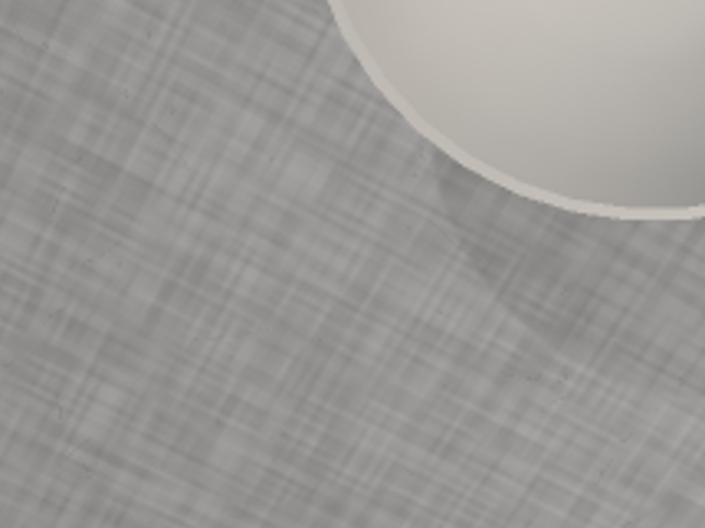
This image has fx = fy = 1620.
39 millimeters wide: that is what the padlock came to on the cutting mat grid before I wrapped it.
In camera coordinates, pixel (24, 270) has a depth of 448 millimeters.
